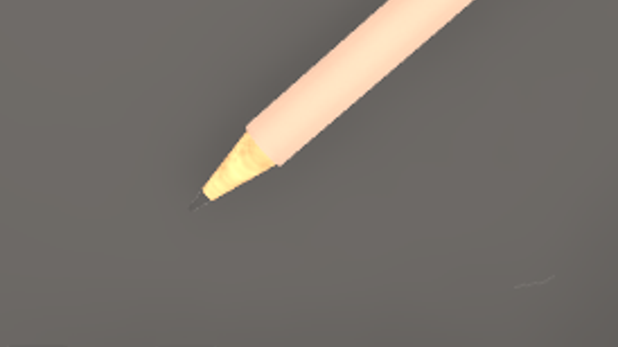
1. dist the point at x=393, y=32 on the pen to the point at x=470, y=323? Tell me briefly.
Approximately 0.071 metres.
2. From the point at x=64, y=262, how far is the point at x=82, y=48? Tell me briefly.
About 0.047 metres.
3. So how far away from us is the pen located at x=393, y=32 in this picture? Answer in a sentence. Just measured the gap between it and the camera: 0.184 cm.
I think there's been a mix-up: it looks like 0.184 metres, not 0.184 cm.
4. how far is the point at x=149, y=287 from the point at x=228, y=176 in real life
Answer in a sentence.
My estimate is 0.034 metres.
